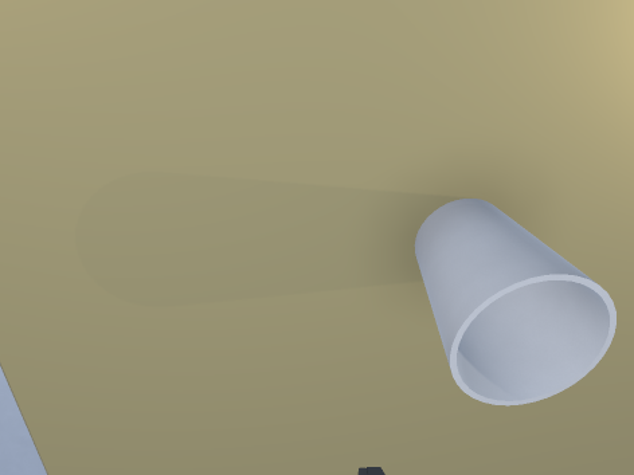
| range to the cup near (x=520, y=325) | 12.7 inches |
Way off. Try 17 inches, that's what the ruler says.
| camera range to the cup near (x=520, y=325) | 17 inches |
